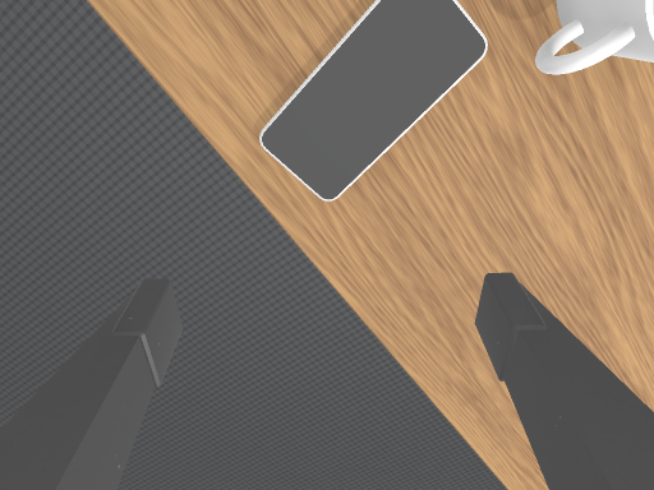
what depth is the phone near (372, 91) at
307 millimetres

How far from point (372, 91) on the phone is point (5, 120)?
1312 millimetres

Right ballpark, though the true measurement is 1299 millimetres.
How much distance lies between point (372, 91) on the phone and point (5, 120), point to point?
1299 millimetres

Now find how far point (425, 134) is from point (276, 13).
132 millimetres

